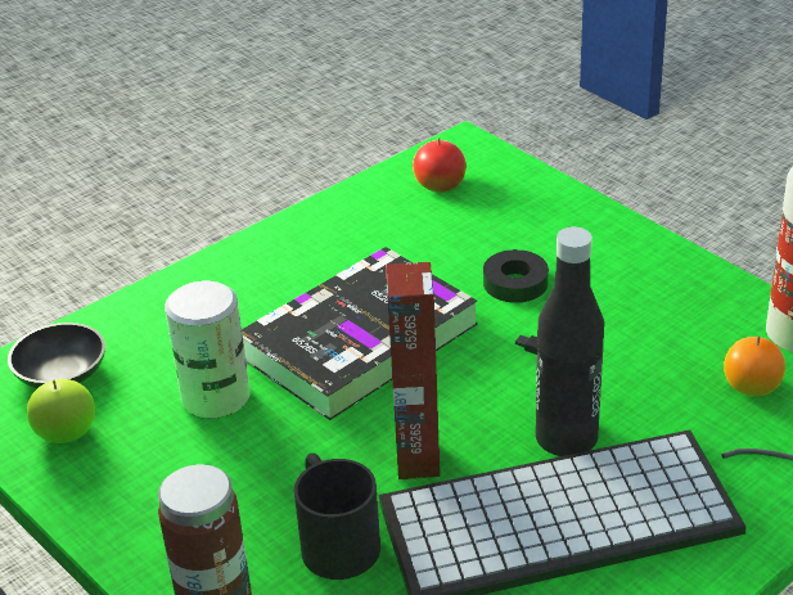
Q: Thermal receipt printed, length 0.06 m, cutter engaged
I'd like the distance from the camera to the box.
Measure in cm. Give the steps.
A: Physical size: about 3.8 cm
Endpoints: (392, 371), (436, 369)
Size in the image = sqrt((436 - 392)^2 + (371 - 369)^2) = 44 px
Focal length: about 1450 px
Distance = focal length * physical size / size in the image = 1450 * 3.8 / 44 = 125.2 cm
